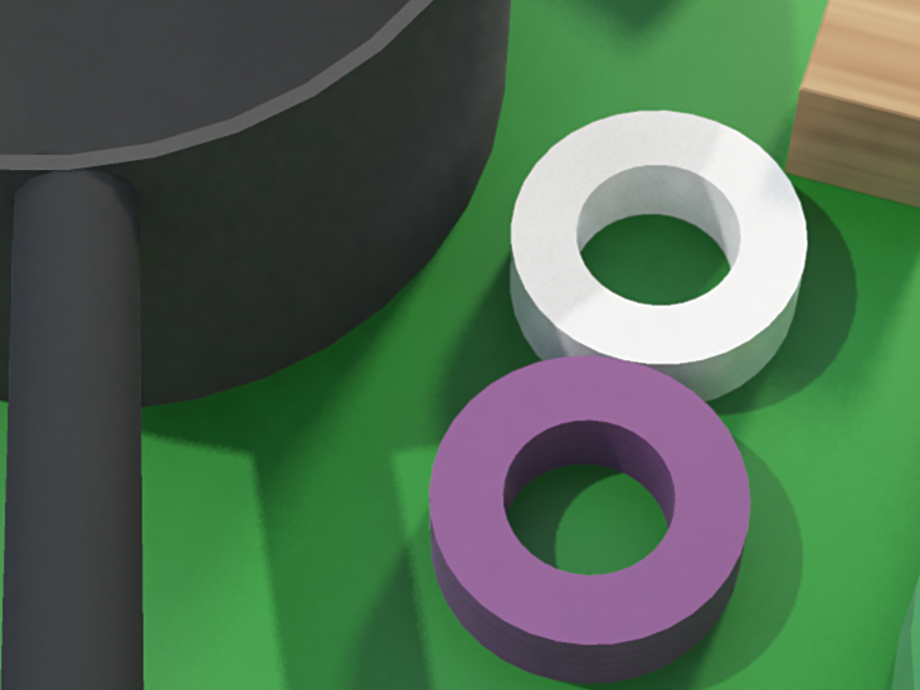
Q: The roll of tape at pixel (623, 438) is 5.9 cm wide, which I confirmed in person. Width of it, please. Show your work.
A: Physical span = 5.9 cm (your figure)
There's nothing to calculate: the width is 5.9 cm.
